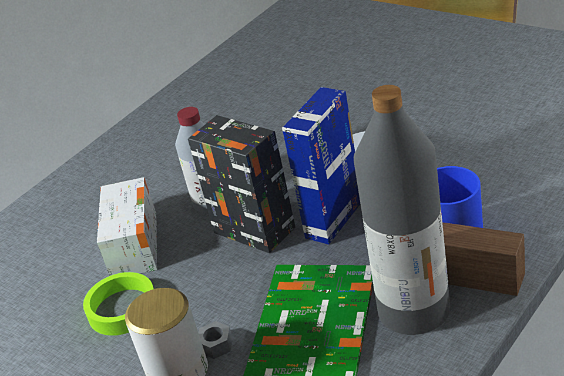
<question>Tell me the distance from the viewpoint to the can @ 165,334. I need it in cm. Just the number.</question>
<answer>105.6</answer>
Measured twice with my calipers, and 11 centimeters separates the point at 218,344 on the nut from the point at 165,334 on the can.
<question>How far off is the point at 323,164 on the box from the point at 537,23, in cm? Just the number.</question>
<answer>222.7</answer>
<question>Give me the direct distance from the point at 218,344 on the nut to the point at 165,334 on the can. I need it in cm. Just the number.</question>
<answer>11</answer>
